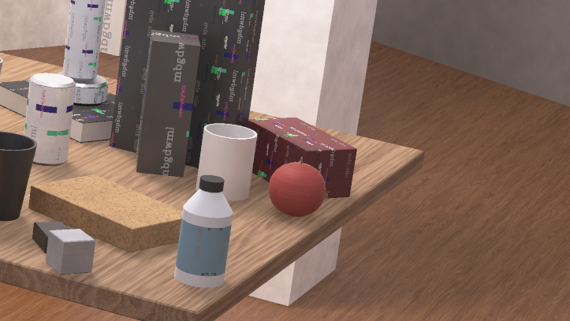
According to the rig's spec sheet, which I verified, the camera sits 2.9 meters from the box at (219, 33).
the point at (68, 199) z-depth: 2.6 meters
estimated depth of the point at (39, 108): 2.8 meters
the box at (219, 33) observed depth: 2.9 meters
